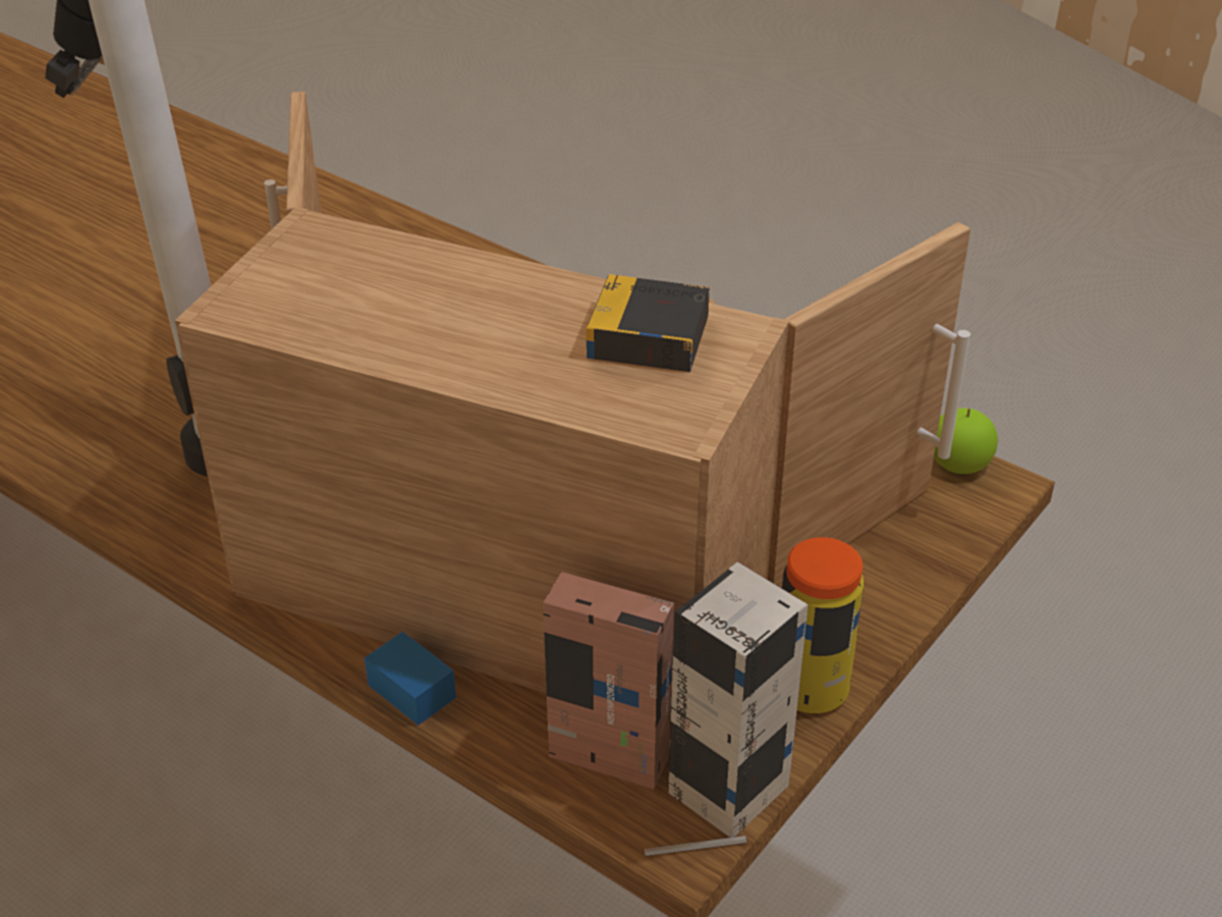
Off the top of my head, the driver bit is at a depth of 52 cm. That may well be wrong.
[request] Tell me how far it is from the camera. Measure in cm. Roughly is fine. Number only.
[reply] 126
